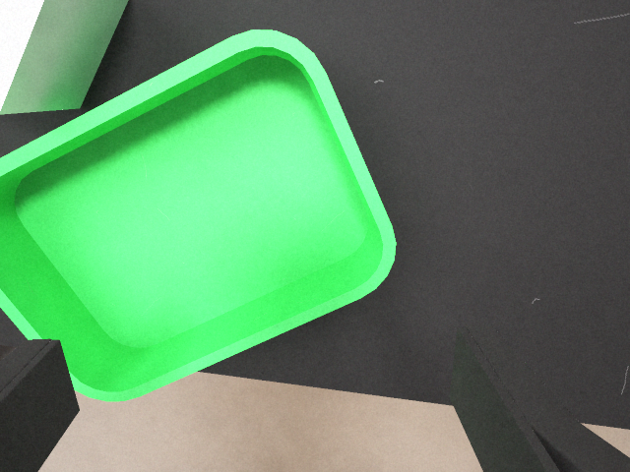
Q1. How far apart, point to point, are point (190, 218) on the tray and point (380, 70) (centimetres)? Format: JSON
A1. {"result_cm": 9.4}

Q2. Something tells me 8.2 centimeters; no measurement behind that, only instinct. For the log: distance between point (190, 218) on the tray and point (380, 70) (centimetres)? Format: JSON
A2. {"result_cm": 9.4}

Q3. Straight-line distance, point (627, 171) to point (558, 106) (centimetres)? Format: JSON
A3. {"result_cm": 4.4}

